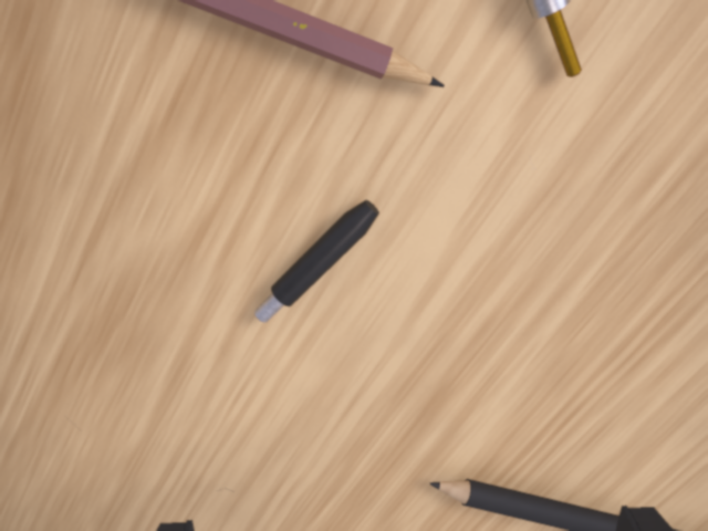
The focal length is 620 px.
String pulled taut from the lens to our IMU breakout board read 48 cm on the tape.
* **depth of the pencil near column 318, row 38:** 15.6 cm.
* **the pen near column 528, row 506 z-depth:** 22.9 cm.
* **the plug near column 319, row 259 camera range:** 18.3 cm.
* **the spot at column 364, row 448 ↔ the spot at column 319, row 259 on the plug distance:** 8.4 cm.
